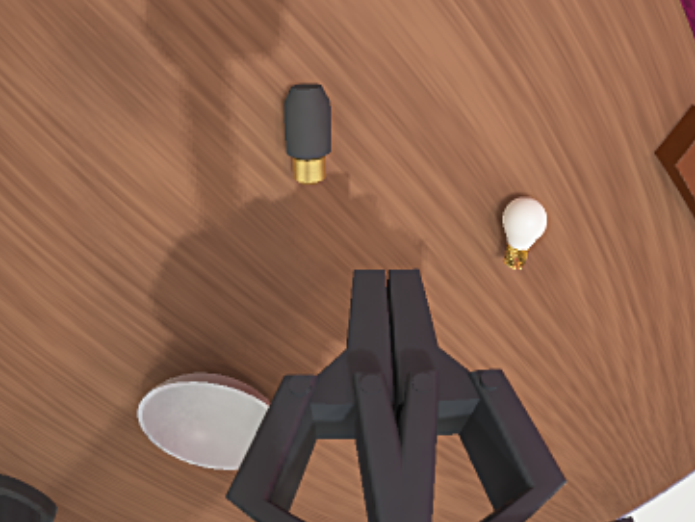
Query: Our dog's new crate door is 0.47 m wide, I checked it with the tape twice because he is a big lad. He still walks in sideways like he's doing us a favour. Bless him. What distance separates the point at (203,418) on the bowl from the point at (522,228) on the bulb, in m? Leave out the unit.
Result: 0.241
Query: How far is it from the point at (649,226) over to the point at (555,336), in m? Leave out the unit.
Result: 0.096
